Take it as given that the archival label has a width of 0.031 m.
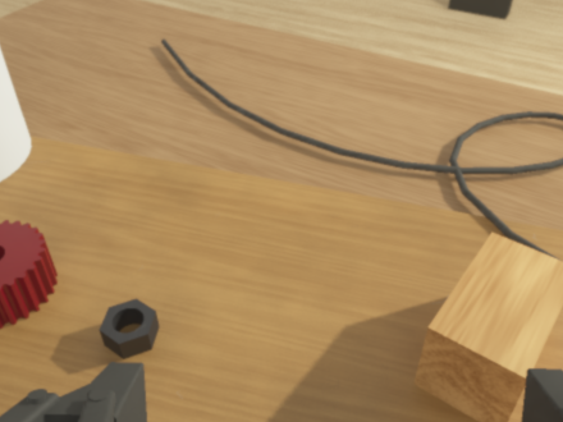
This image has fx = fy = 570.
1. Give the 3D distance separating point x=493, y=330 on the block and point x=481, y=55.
1.781 m
